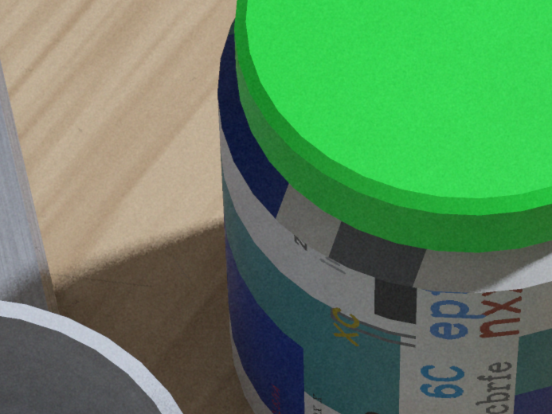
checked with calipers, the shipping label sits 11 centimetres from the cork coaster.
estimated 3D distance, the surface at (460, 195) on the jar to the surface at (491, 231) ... 0.9 centimetres
